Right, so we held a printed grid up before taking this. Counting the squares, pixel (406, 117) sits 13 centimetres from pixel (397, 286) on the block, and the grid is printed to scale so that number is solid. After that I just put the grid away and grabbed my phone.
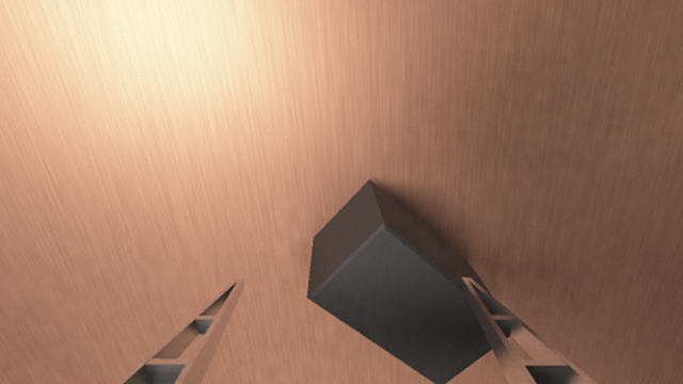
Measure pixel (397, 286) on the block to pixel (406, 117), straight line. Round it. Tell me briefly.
From what you told me, 13 centimetres.
